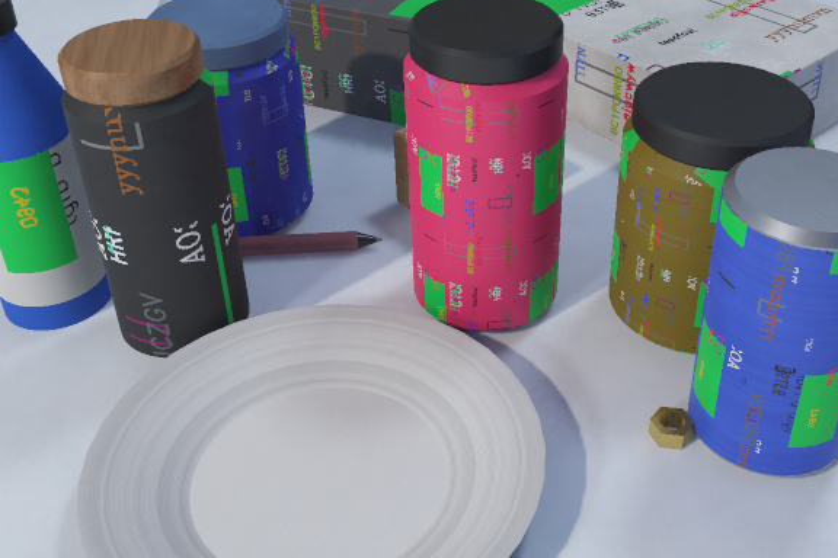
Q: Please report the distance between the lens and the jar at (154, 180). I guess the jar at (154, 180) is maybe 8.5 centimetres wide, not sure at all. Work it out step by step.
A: Physical size ≈ 5.9 cm
Edges: (88, 202), (226, 167)
Size in the image = sqrt((226 - 88)^2 + (202 - 167)^2) = 142 px
Focal length ≈ 1020 px
Depth = focal length * physical size / size in the image = 1020 * 5.9 / 142 = 42.4 cm
